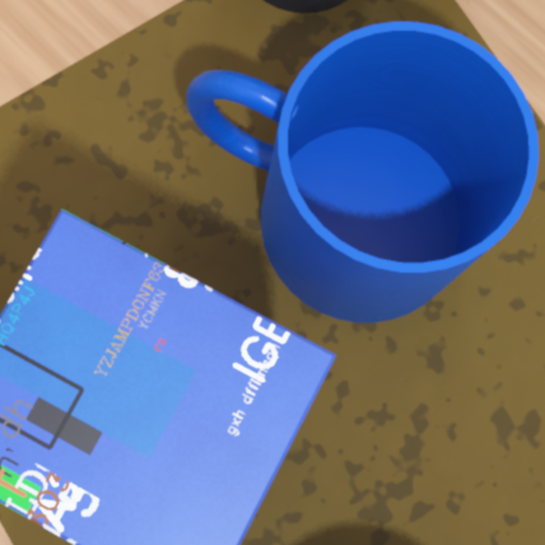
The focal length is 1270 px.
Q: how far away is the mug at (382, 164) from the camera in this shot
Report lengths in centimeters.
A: 51.4 centimetres
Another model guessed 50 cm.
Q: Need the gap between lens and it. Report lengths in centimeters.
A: 51.4 centimetres
